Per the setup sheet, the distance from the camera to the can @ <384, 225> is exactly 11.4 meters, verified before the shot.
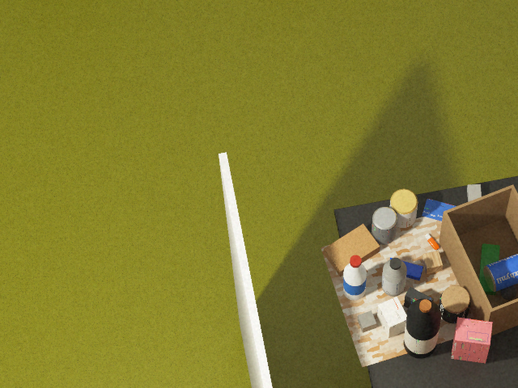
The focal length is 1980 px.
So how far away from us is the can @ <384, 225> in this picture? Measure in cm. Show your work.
Depth: about 1140.0 cm (from the question)
No estimate is needed, so the answer is 1140.0 cm.
